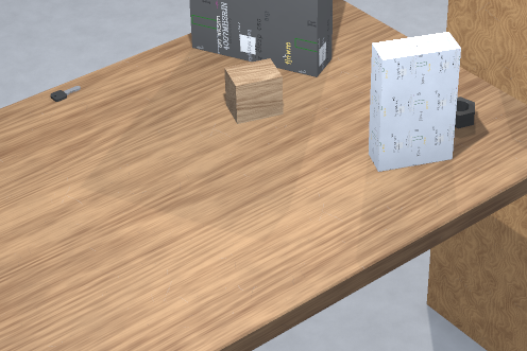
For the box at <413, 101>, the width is 10 cm.
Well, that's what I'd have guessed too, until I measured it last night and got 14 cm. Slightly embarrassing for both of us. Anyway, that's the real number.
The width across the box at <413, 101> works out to 14 cm.
